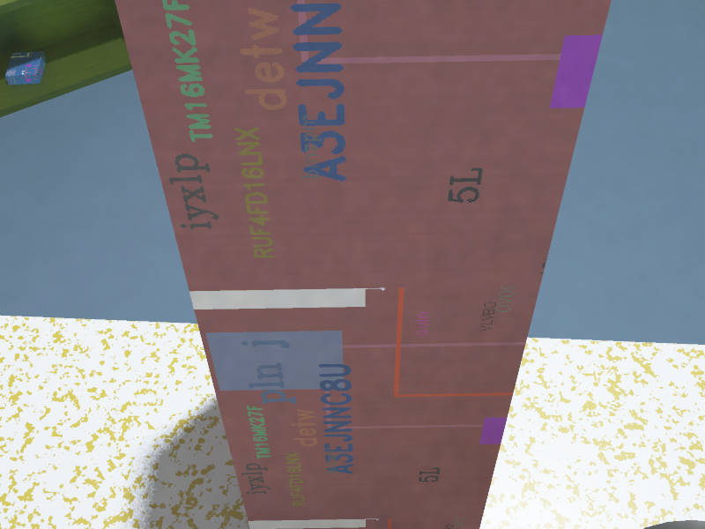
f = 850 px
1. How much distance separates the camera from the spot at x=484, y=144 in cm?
13.9cm
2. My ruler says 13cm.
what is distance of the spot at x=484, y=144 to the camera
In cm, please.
13cm
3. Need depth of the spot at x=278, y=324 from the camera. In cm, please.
16.5cm
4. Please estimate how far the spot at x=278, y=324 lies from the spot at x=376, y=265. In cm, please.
2.5cm
